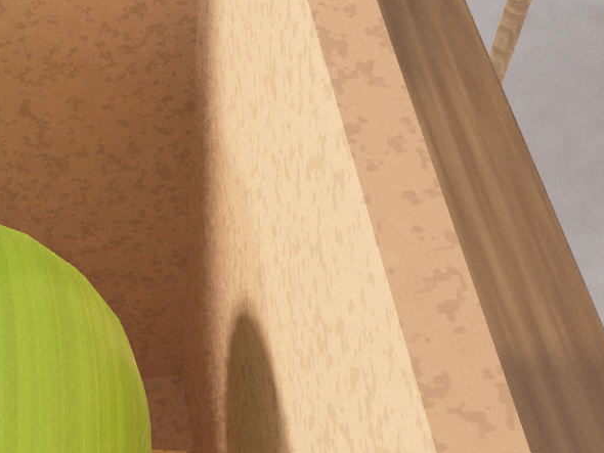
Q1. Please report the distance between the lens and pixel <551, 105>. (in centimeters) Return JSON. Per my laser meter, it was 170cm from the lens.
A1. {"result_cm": 170}

